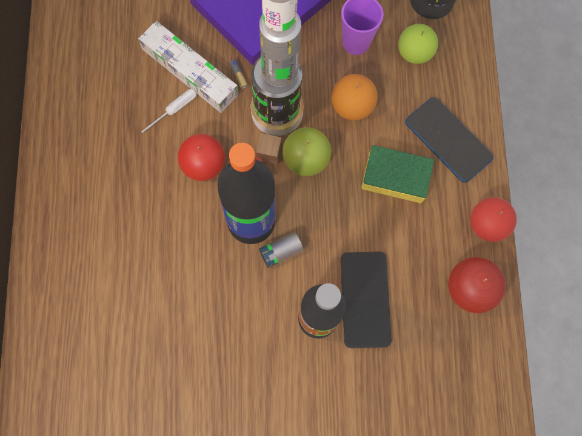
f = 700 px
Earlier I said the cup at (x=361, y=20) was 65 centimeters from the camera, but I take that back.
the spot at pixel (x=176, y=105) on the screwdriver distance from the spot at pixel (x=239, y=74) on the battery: 11 centimeters.
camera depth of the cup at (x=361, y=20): 117 centimeters.
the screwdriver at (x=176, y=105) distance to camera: 114 centimeters.
